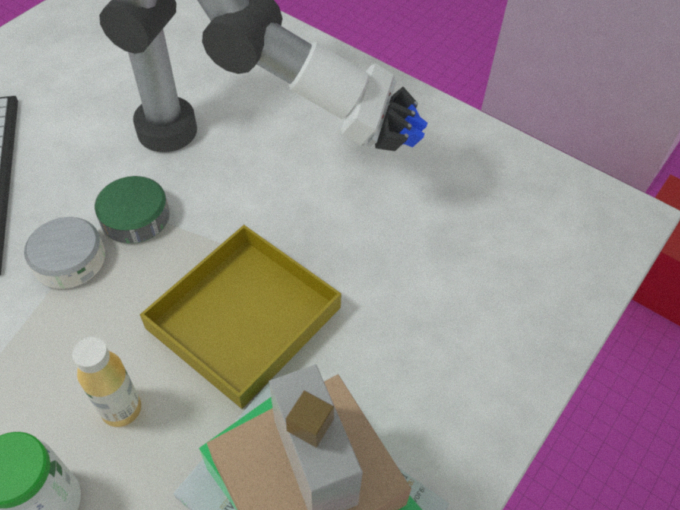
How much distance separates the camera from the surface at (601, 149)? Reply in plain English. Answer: About 2.143 meters.
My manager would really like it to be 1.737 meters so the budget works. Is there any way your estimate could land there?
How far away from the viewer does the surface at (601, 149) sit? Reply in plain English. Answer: Approximately 2.143 meters.
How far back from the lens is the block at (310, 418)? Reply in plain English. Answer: It's 0.507 meters away.
